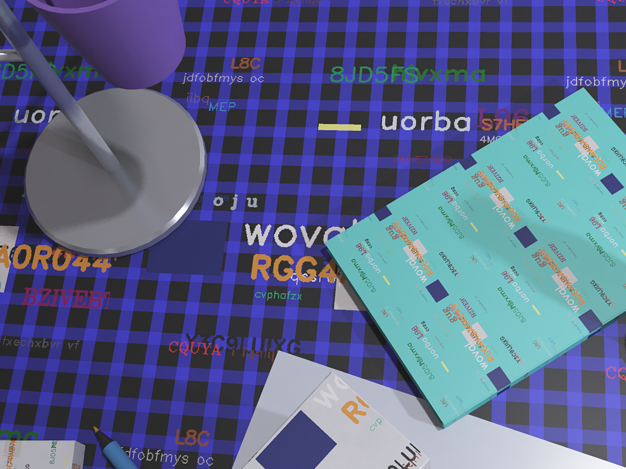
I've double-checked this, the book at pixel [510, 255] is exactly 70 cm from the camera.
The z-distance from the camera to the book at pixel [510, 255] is 70 cm.
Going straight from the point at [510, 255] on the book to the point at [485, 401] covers 11.3 cm.
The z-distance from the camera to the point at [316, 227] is 74.9 cm.
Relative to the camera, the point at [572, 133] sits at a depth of 73.3 cm.
